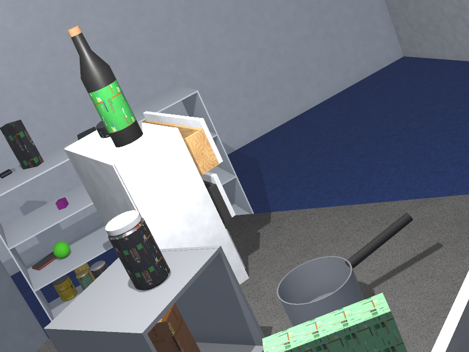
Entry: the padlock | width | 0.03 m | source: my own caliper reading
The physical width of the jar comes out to 0.08 m.
